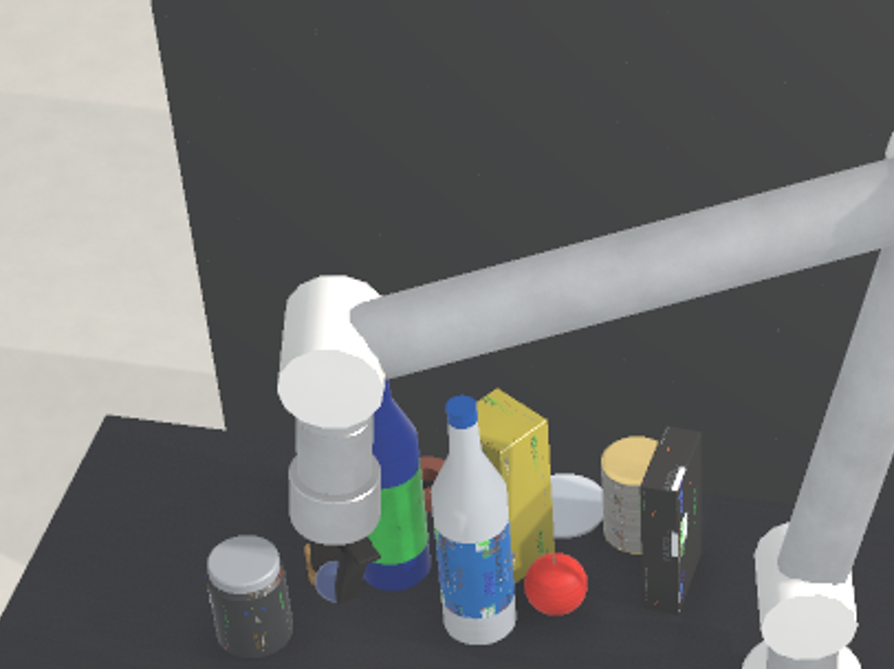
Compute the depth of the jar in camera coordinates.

The depth is 263 centimeters.

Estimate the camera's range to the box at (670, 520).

Depth: 263 centimeters.

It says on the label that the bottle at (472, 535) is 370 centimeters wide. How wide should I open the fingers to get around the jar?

8 centimeters

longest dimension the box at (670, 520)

20 centimeters or so.

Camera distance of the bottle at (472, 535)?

Around 259 centimeters.

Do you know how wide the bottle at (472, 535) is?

I think there's been a mix-up: it looks like 7 centimeters, not 370 centimeters.

